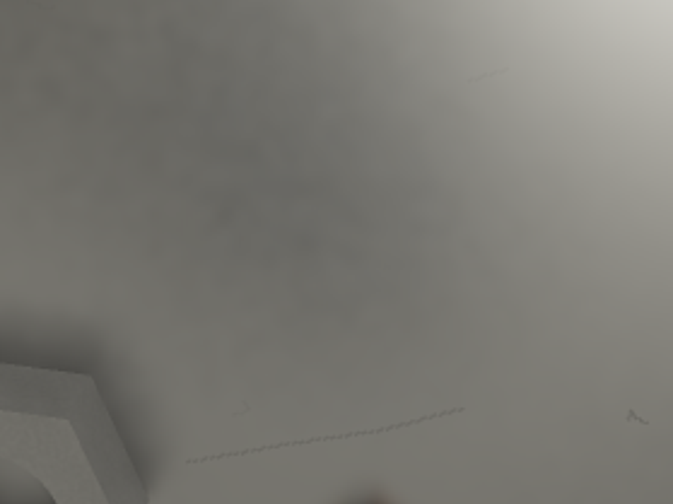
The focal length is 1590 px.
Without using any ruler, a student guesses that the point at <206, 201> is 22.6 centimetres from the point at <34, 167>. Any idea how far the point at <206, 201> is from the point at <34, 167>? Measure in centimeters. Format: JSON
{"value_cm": 2.6}
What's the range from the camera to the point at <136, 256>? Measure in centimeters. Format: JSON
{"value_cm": 24}
